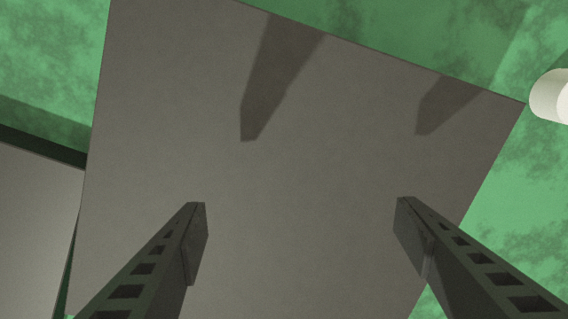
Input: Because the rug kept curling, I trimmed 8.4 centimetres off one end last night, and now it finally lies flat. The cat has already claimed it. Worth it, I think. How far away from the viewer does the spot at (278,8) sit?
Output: about 19 centimetres
